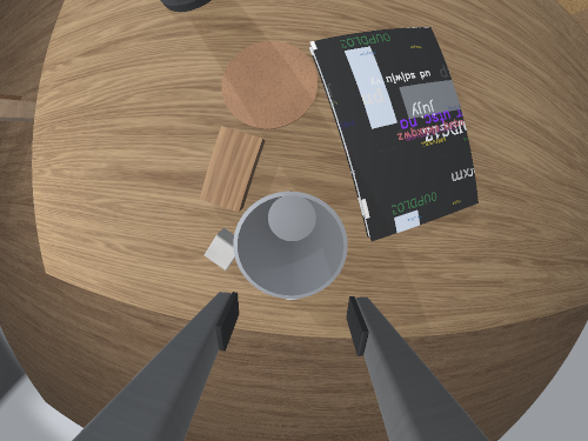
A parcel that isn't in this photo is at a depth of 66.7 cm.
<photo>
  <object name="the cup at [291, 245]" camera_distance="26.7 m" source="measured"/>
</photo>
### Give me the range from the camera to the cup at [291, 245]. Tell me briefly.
I think there's been a mix-up: it looks like 26.7 cm, not 26.7 m.

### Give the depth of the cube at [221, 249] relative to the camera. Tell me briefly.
Maybe 25.1 cm.

